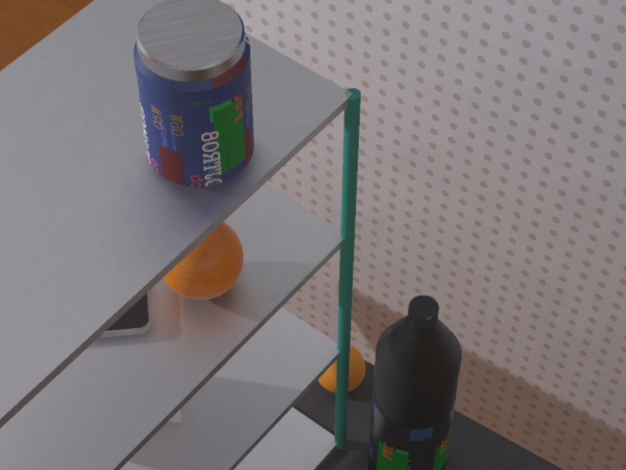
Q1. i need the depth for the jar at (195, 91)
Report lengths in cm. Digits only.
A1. 104

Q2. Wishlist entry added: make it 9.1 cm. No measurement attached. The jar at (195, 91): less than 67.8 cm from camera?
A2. nope

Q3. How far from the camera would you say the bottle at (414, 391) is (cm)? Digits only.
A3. 142.4

